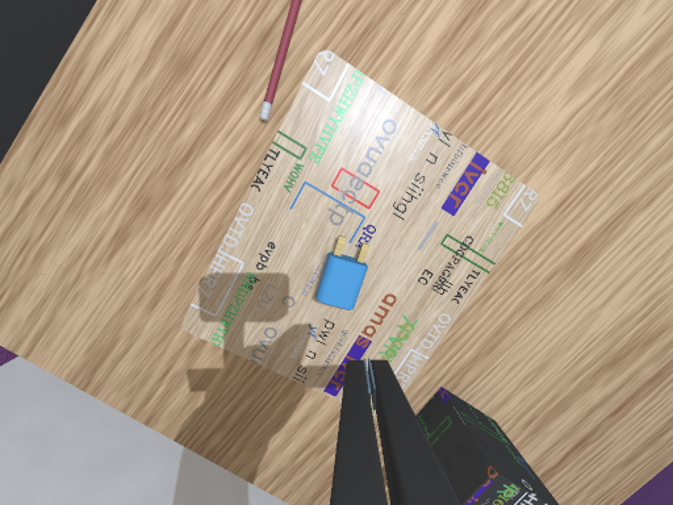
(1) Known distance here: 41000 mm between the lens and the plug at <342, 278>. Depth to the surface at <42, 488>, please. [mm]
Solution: 376 mm
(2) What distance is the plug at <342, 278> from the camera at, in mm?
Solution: 41000 mm can't be right. It looks like about 236 mm.
